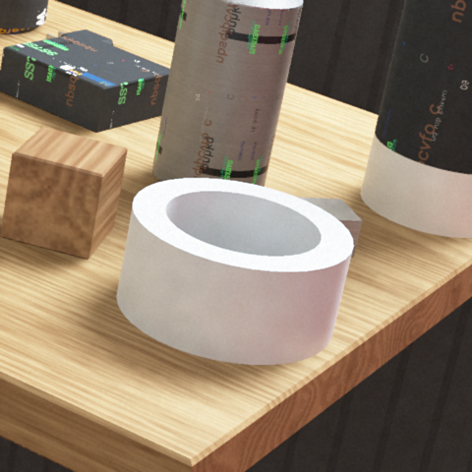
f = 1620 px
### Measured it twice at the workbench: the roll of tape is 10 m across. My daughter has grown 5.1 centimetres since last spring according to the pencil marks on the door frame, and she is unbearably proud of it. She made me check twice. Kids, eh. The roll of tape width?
I think there's been a mix-up: it looks like 10.4 centimetres, not 10 m.

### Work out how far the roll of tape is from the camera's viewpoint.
72.8 centimetres.

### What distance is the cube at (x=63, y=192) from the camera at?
80.2 centimetres.

